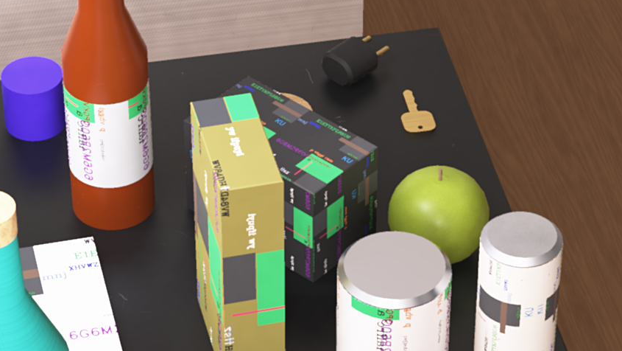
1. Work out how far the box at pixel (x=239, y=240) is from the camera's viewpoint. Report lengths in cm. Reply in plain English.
The camera sees the box at pixel (x=239, y=240) at a depth of 162 centimetres.
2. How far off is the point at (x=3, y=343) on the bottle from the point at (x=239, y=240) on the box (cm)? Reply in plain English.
Straight-line distance, the point at (x=239, y=240) on the box to the point at (x=3, y=343) on the bottle: 24 centimetres.
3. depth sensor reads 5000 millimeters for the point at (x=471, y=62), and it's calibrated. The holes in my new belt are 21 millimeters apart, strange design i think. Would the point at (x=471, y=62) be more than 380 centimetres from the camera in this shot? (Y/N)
Y
